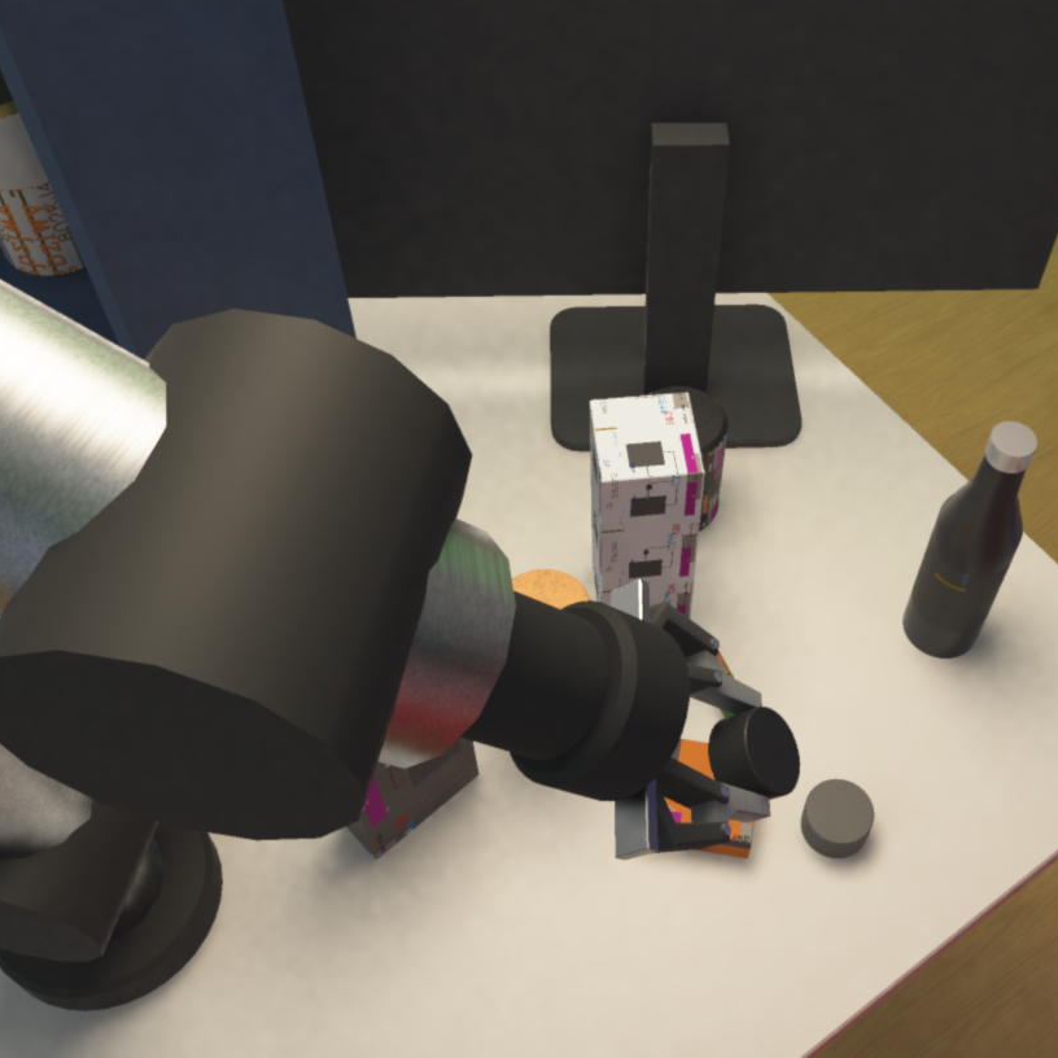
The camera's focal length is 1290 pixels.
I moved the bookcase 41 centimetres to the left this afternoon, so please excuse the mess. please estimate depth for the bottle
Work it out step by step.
Actual size ≈ 5.7 cm
Opposite edges: (935, 522), (1013, 555)
Size in pixels = √((1013 − 935)² + (555 − 522)²) = 85 px
Distance from the camera = focal length × actual size ÷ size in pixels = 1290 × 5.7 ÷ 85 = 86.5 cm
